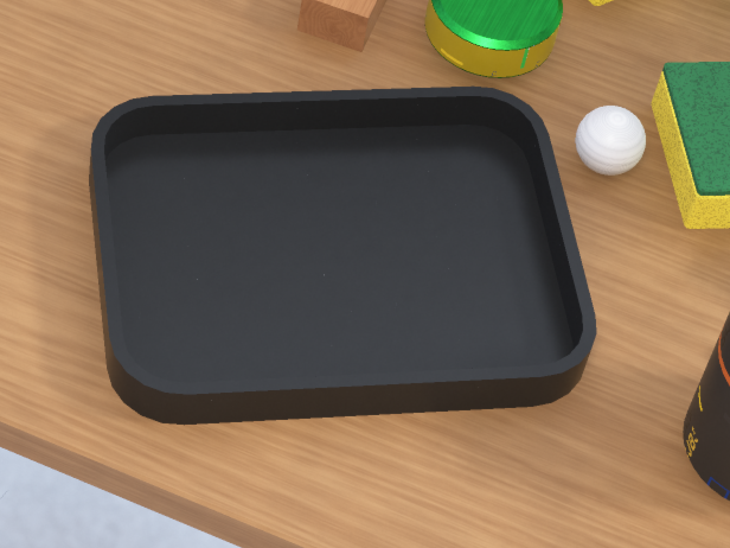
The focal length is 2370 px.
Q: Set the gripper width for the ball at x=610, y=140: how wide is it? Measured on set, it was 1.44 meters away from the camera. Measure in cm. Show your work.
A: Distance ≈ 144.0 cm (as stated)
Edges: (576, 140), (645, 140)
Size in pixels = 645 - 576 = 69 px
Physical size = distance · size in pixels / focal length = 144.0 · 69 / 2370 = 4.2 cm
